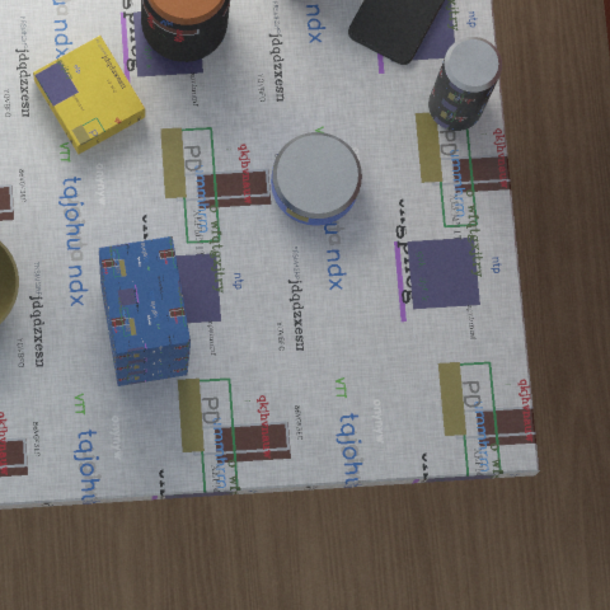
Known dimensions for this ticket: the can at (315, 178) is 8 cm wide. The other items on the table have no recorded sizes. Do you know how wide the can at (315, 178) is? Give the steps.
Physical size = 8.0 cm (as stated)
So the width is 8.0 cm.
